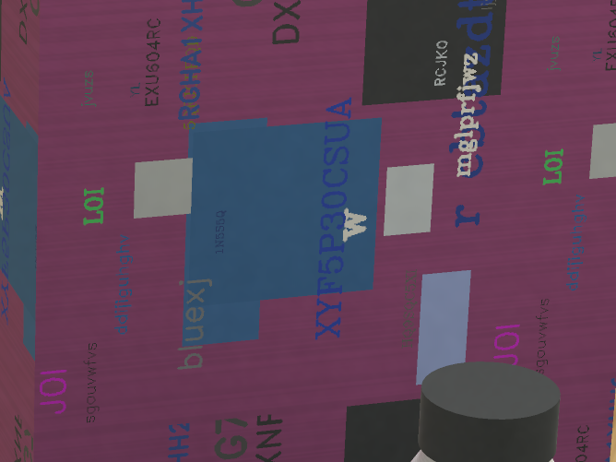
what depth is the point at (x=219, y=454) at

Approx. 34.1 in

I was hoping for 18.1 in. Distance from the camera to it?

Approx. 34.1 in

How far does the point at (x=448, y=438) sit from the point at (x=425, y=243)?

Approx. 3.9 in

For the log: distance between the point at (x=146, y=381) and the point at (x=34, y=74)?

Approx. 3.2 in

